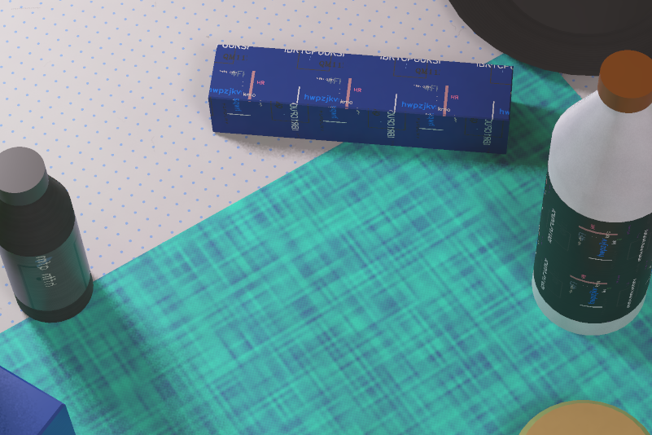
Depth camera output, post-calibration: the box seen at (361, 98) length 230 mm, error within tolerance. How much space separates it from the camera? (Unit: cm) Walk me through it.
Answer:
Real size ≈ 23.0 cm (from the question)
Edges: (210, 87), (509, 110)
Apparent size = √((509 - 210)² + (110 - 87)²) = 300 px
Focal length ≈ 1860 px
Distance = focal length × real size / apparent size = 1860 × 23.0 / 300 = 142.6 cm
